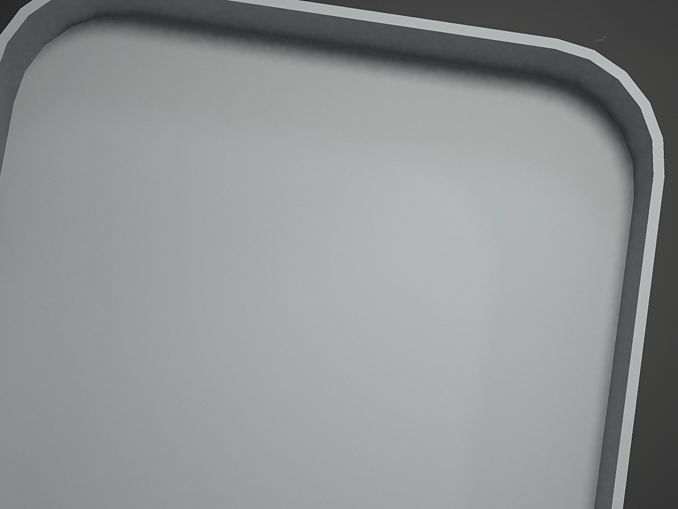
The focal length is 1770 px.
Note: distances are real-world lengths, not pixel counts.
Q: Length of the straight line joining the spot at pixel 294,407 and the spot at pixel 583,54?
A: It comes to 13 centimetres.
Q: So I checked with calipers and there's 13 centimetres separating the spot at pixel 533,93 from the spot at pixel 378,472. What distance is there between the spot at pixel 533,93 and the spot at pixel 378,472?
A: Straight line: 13 centimetres.
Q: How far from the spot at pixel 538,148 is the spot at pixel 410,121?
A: I get 4 centimetres.
